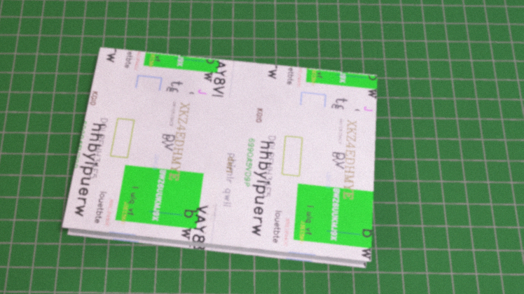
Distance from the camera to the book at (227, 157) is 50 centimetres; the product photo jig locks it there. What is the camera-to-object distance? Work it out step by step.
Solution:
Depth = 50.0 cm (as stated)
No estimate is needed, so the answer is 50.0 cm.
